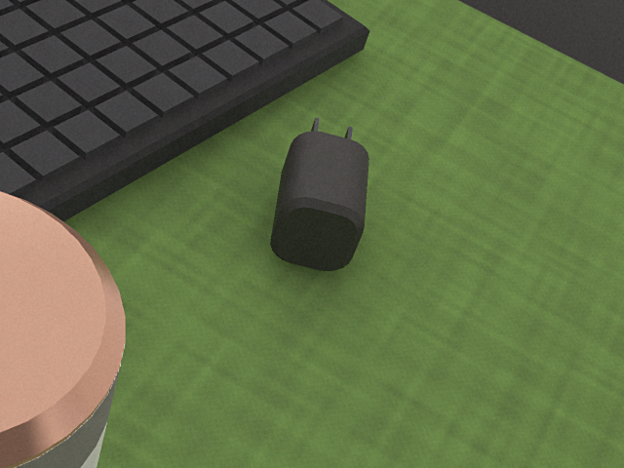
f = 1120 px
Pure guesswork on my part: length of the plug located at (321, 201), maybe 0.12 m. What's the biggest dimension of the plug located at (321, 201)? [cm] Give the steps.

Distance from the camera ≈ 39.0 cm
Edge pixels: (311, 268), (333, 135)
Apparent size = √((333 − 311)² + (268 − 135)²) = 135 px
True size = distance from the camera × apparent size / focal length = 39.0 × 135 / 1120 = 4.7 cm
